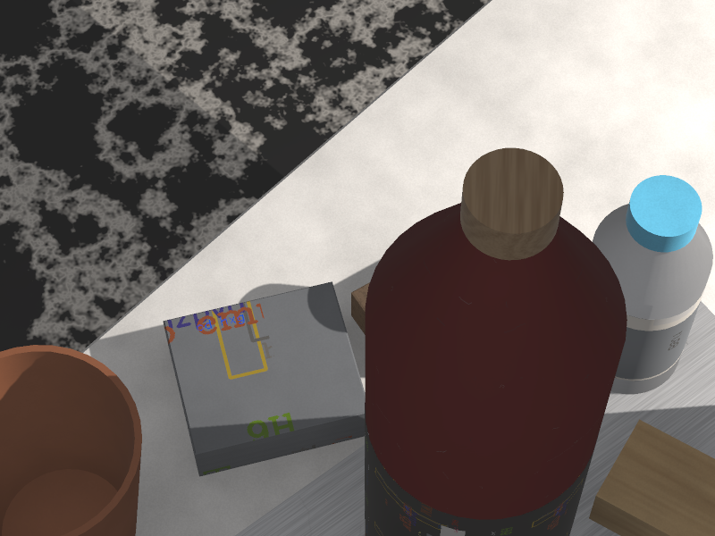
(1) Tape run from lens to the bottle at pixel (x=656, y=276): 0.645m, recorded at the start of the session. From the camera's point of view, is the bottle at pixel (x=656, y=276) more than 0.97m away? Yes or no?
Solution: No
